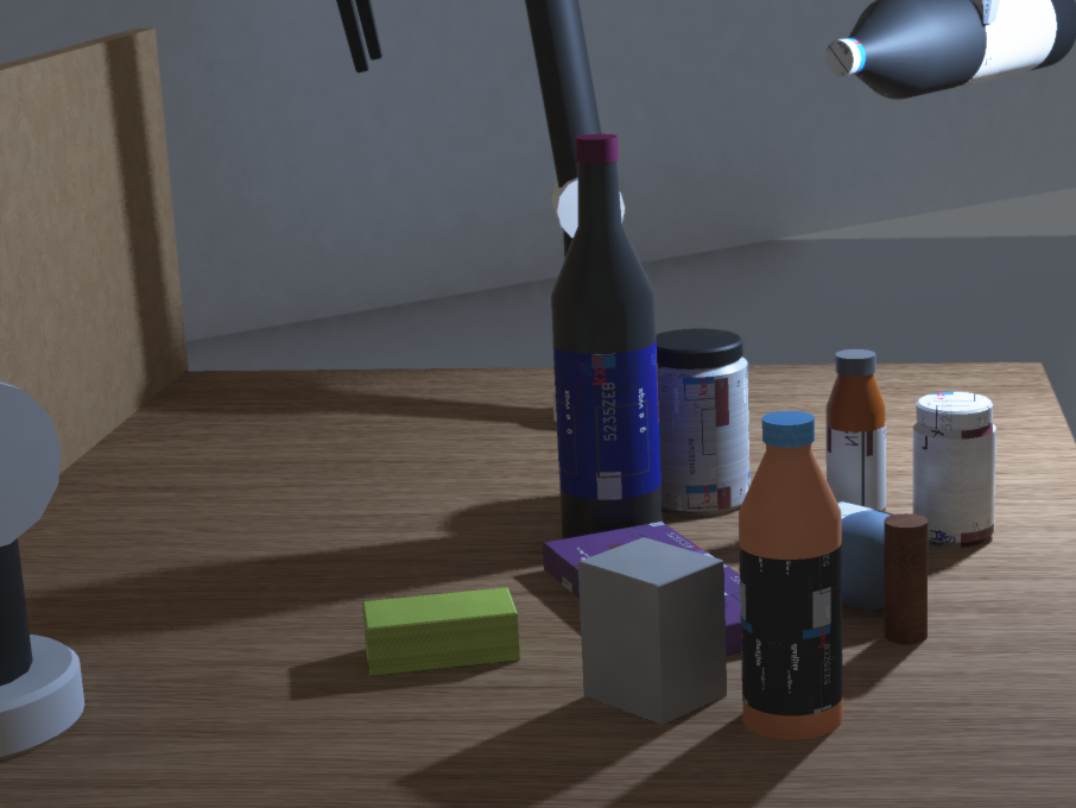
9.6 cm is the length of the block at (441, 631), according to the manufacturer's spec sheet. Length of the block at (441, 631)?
9.6 cm.

